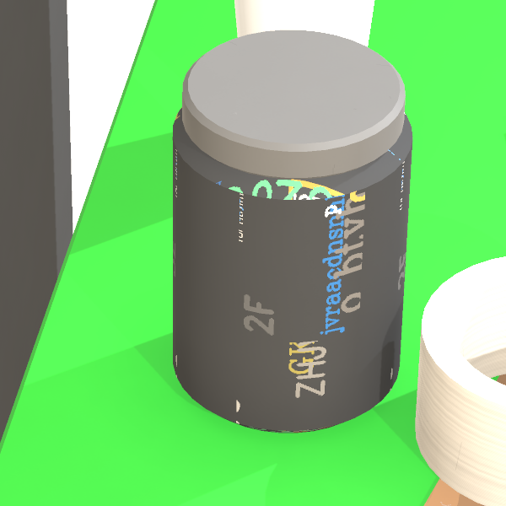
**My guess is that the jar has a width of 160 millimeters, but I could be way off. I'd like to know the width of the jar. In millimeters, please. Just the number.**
85

